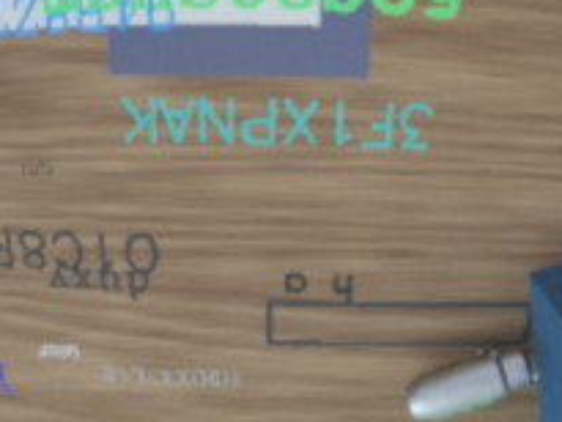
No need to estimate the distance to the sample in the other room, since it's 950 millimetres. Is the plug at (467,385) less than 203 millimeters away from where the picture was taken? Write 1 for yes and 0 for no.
0
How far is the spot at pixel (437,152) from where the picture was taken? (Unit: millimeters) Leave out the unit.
236
